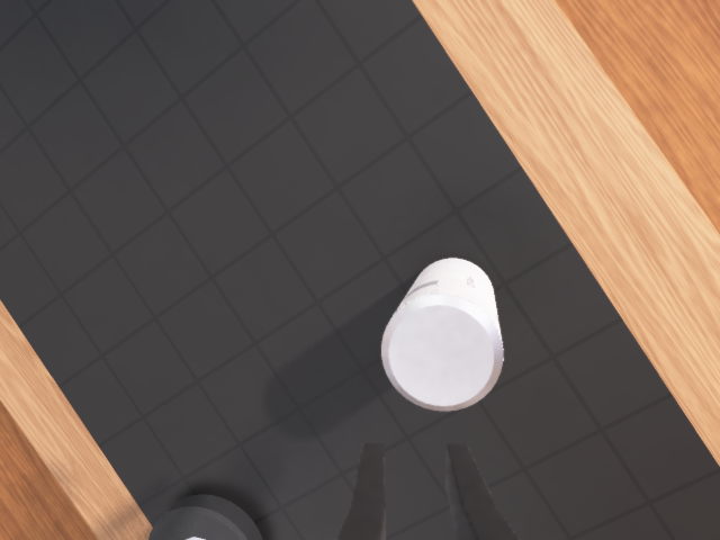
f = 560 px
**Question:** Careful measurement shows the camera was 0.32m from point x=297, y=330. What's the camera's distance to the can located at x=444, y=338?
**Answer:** 0.193m.

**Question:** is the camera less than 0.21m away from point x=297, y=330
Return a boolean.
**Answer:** False

